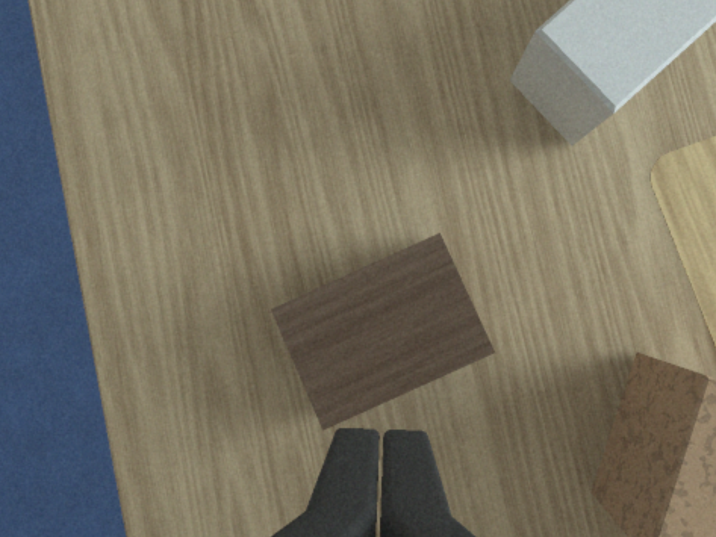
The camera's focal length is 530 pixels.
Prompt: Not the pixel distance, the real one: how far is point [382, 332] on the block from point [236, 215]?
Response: About 8.1 cm.

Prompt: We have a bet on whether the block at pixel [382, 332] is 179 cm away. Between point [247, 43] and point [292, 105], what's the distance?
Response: About 3.3 cm.

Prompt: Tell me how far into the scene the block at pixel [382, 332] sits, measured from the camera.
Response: About 19.1 cm.

